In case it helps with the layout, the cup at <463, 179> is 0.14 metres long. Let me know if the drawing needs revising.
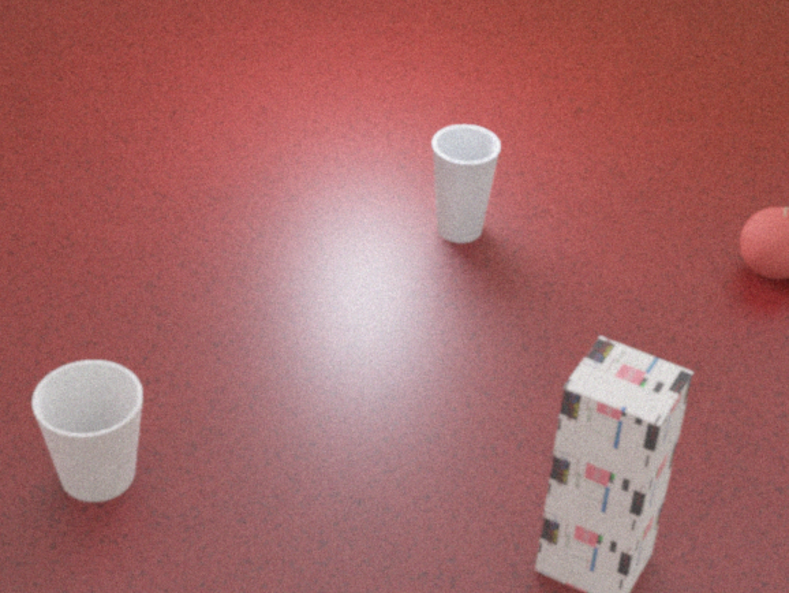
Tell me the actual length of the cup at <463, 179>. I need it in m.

0.14

